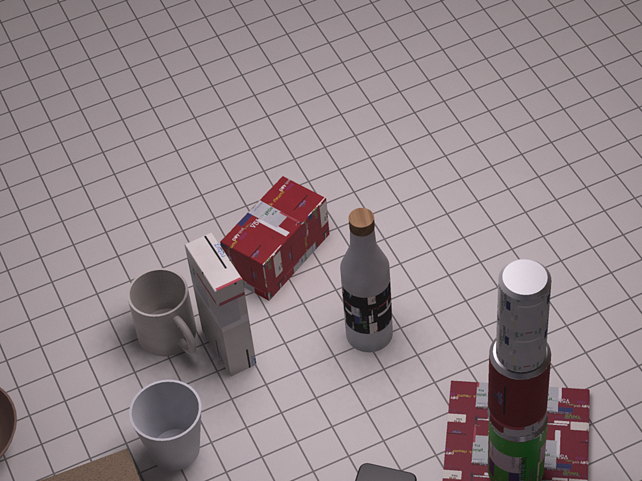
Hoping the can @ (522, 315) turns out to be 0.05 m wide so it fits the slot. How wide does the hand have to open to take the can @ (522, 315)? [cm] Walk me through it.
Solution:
Depth ≈ 164.7 cm
Edges: (497, 314), (548, 316)
Size in pixels = √((548 - 497)² + (316 - 314)²) = 51 px
Focal length ≈ 1620 px
Real size = depth · size in pixels / focal length = 164.7 · 51 / 1620 = 5.2 cm
